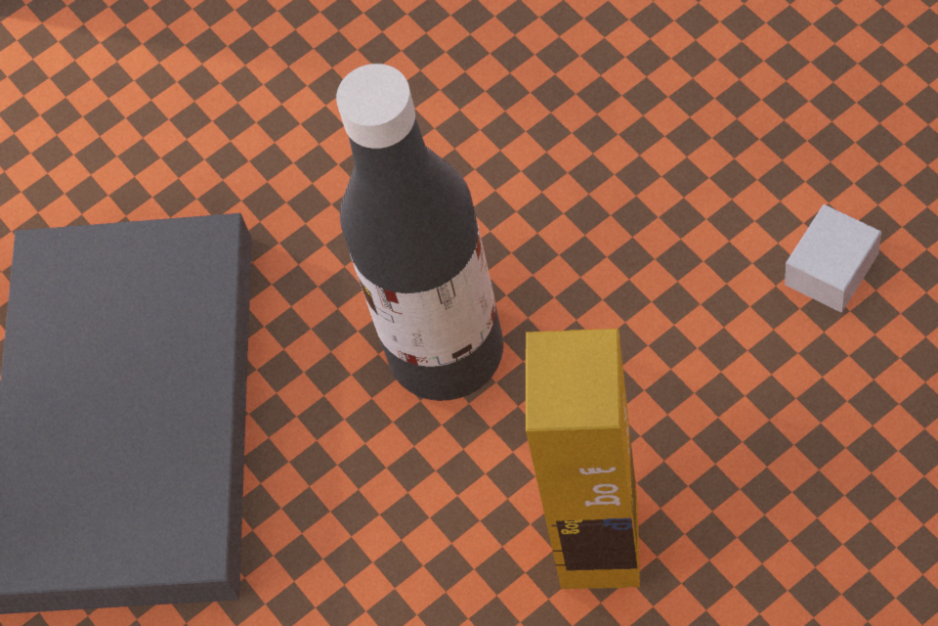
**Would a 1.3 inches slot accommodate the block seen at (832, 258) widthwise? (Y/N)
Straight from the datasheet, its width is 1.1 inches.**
Y

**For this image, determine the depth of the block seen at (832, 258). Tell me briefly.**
Along the camera's viewing axis, the block seen at (832, 258) is 30.5 inches out.

